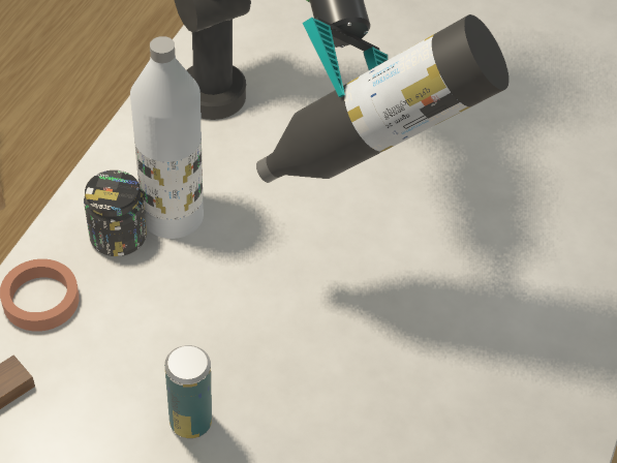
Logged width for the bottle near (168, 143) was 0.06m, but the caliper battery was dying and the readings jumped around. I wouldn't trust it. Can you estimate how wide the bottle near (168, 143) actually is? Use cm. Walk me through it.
Depth ≈ 140.6 cm
Edge pixels: (135, 138), (201, 136)
Size in pixels = √((201 - 135)² + (138 - 136)²) = 66 px
Focal length ≈ 1100 px
True size = depth × size in pixels / focal length = 140.6 × 66 / 1100 = 8.4 cm
